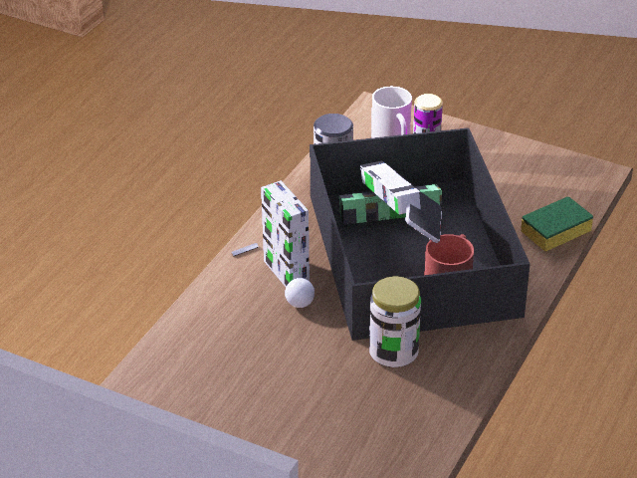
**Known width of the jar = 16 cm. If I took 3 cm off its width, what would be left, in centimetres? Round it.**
13 cm

